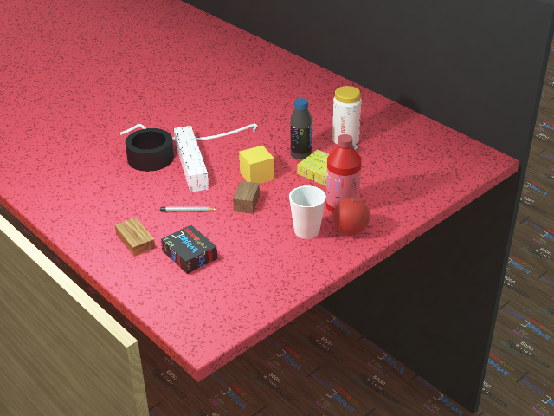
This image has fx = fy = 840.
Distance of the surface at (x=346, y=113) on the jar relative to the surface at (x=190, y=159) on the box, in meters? 0.36 meters
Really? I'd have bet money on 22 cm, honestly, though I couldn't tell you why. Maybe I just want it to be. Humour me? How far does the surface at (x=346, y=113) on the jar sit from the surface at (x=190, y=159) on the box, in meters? 0.36 meters
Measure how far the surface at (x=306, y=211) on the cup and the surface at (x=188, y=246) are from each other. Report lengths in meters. 0.24 meters
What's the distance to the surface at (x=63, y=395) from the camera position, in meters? 1.6 meters
